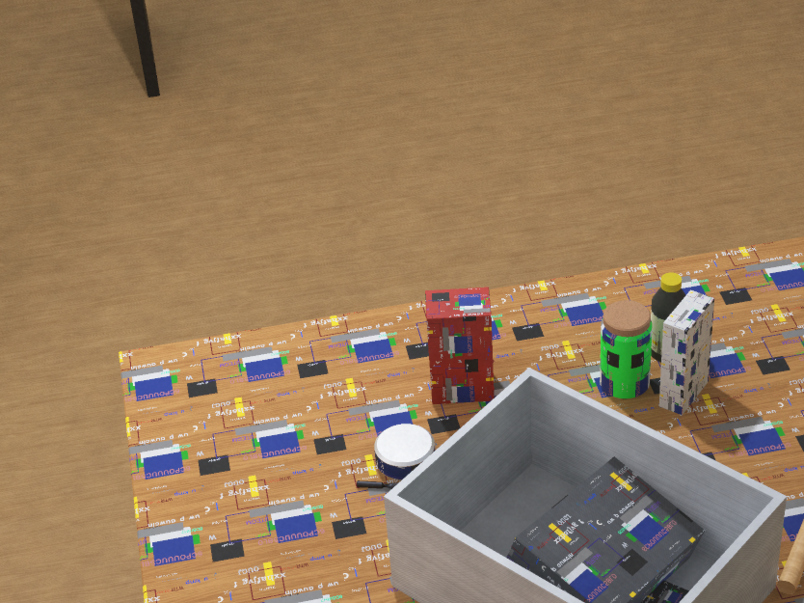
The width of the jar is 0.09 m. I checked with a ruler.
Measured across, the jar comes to 0.09 m.
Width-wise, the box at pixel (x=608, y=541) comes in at 0.21 m.
